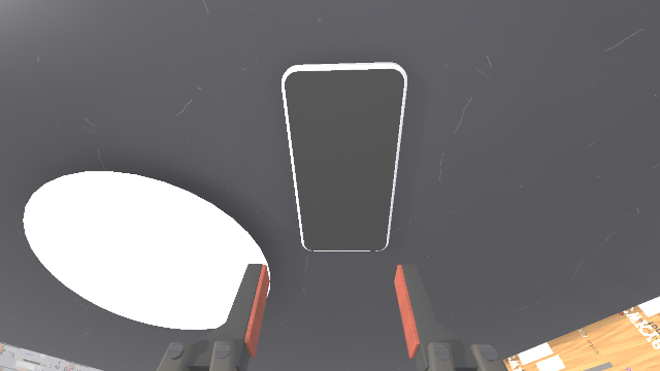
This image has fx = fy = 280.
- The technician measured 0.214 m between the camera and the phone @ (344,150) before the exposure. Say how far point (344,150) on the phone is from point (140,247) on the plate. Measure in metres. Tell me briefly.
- 0.238m
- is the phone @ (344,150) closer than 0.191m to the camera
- no
